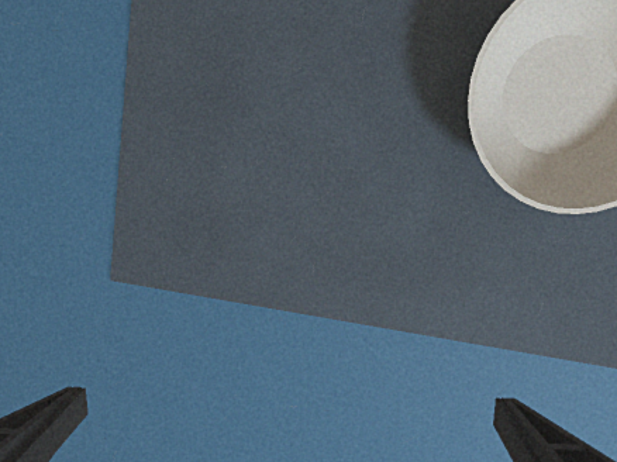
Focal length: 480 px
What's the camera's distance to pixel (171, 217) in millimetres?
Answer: About 313mm.
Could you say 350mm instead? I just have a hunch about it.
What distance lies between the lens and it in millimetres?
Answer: About 313mm.
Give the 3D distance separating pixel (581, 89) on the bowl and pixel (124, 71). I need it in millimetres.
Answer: About 270mm.
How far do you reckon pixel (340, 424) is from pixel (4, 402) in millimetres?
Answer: About 244mm.
